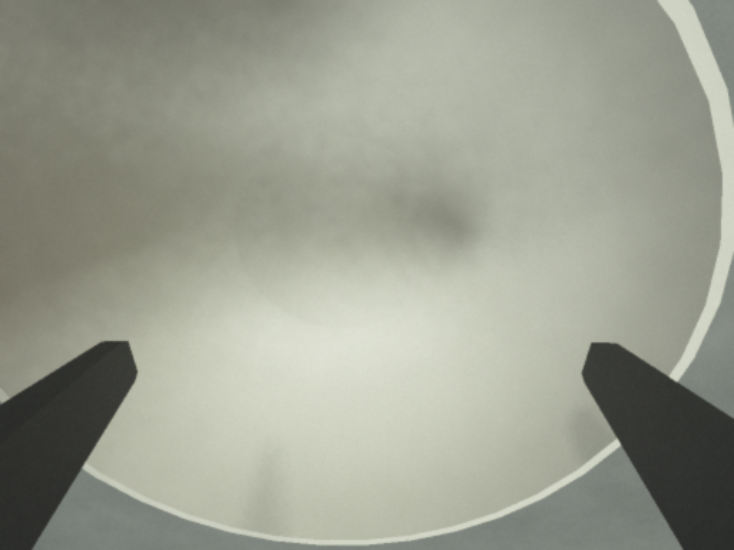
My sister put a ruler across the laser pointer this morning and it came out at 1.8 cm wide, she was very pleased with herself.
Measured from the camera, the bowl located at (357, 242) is 14 cm away.
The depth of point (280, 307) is 15.4 cm.
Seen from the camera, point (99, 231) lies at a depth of 11.6 cm.
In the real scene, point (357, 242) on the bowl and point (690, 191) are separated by 9.1 cm, point to point.
